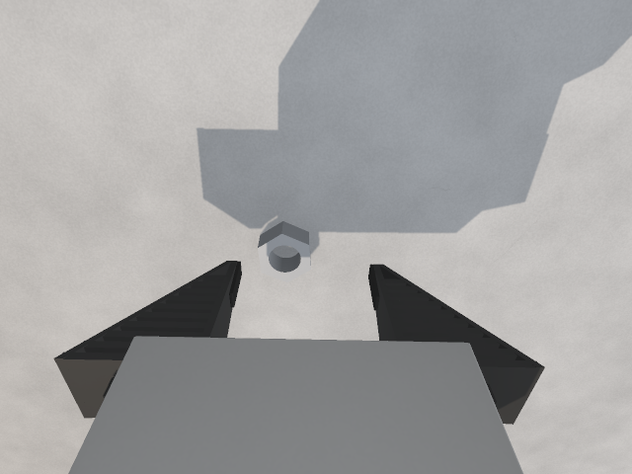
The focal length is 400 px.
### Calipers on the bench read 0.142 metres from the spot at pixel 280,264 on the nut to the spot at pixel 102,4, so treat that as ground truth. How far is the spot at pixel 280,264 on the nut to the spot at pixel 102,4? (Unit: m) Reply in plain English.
The answer is 0.142 metres.

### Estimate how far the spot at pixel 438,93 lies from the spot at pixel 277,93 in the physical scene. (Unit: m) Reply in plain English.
It comes to 0.074 metres.

